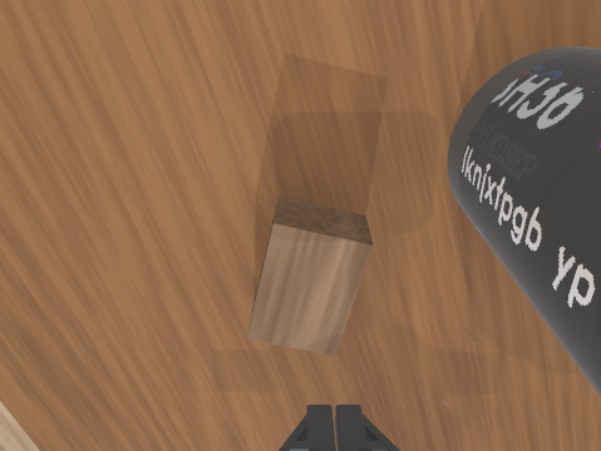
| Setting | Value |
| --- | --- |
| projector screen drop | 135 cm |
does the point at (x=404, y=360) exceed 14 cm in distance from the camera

Yes.

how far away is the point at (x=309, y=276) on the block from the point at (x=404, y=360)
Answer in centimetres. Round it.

Between the point at (x=309, y=276) on the block and the point at (x=404, y=360), the distance is 7 cm.

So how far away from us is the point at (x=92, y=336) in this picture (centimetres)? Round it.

Measured from the camera, the point at (x=92, y=336) is 19 cm away.

